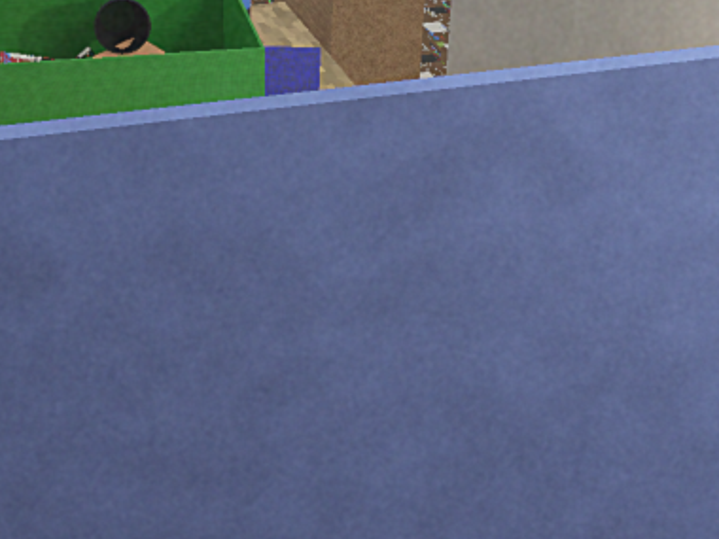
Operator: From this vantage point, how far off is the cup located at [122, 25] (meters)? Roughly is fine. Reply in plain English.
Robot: Roughly 2.12 meters from the viewpoint.
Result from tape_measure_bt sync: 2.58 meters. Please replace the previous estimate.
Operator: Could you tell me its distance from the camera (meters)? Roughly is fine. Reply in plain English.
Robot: 2.58 meters from the camera.
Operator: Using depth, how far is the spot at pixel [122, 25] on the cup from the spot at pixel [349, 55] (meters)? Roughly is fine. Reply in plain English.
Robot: 2.08 meters
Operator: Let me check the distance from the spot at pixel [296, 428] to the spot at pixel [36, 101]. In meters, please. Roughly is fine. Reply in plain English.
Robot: I get 1.05 meters.
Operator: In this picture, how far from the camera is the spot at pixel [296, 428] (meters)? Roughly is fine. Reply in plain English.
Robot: 1.41 meters from the camera.
